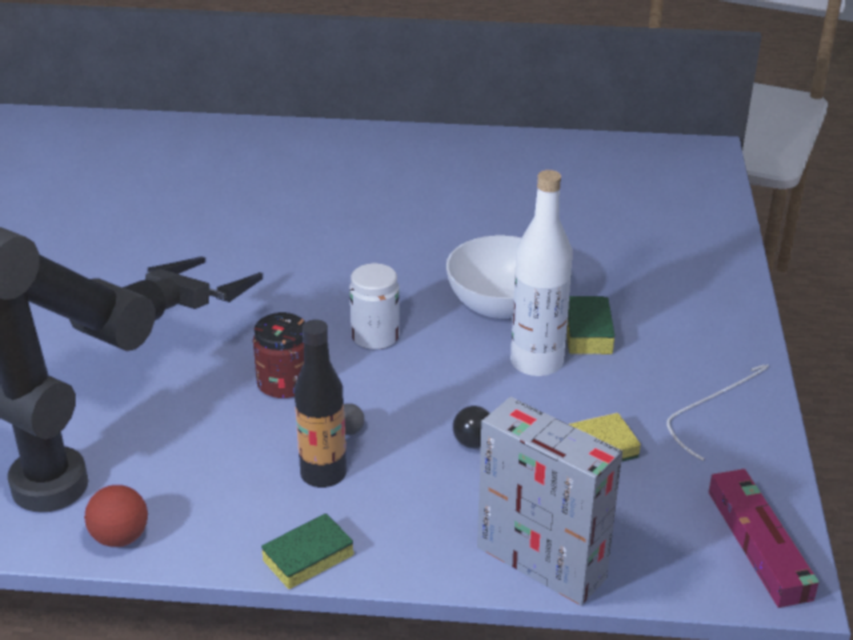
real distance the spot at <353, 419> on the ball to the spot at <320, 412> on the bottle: 0.13 meters.
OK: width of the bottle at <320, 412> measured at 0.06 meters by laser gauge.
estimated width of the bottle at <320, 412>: 0.06 meters.
